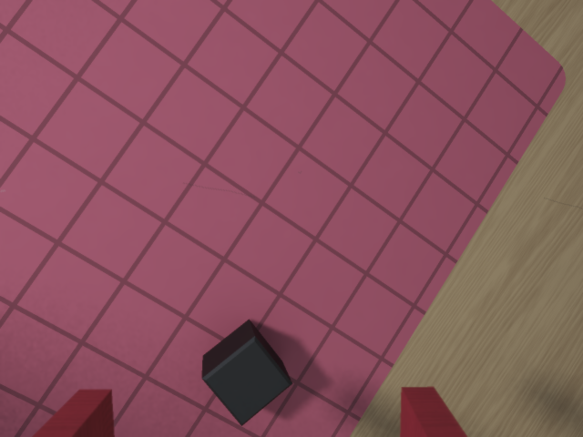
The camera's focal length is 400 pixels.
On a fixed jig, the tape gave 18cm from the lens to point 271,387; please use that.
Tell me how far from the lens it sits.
18cm
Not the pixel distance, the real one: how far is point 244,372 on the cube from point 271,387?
about 1.4cm
